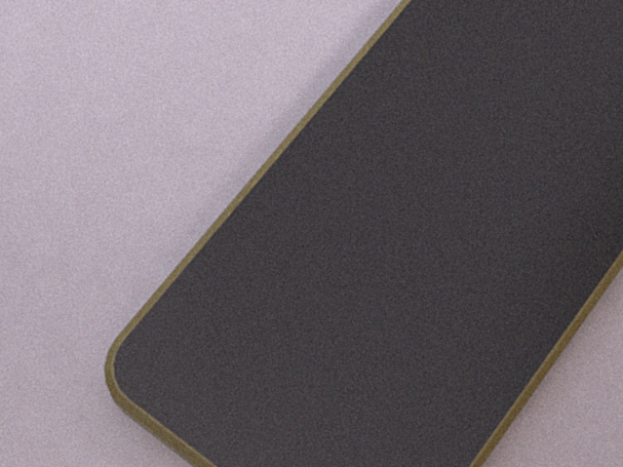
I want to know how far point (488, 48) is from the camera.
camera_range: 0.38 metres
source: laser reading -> 0.38 metres
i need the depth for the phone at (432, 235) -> 0.36 metres
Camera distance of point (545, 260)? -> 0.36 metres
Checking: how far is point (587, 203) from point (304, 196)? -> 0.08 metres
